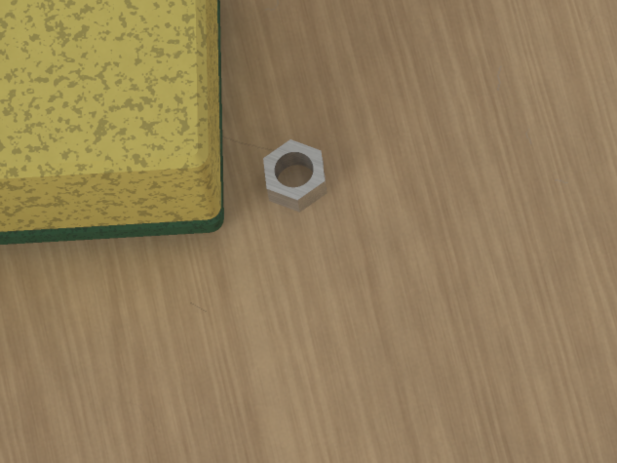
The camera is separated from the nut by 81.6 cm.
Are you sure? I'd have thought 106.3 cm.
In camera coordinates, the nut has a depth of 81.6 cm.
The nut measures 1.3 cm across.
